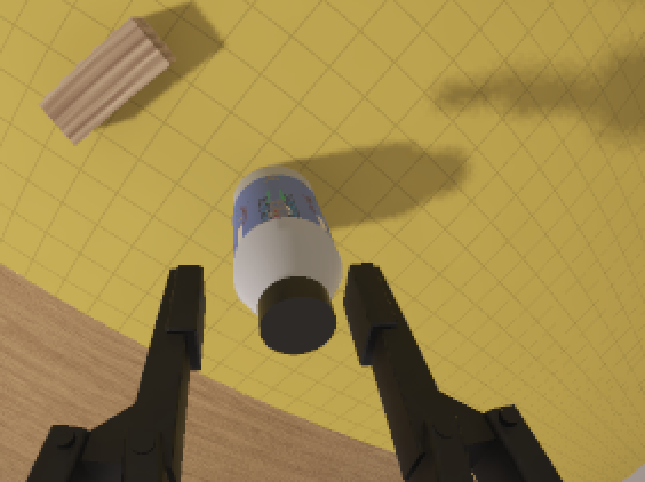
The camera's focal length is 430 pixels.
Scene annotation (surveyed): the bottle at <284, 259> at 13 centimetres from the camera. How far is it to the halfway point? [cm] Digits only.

6.5

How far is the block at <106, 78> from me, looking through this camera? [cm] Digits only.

13.2

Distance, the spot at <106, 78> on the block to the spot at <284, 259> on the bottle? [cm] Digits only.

9.1

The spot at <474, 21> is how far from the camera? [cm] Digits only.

16.8

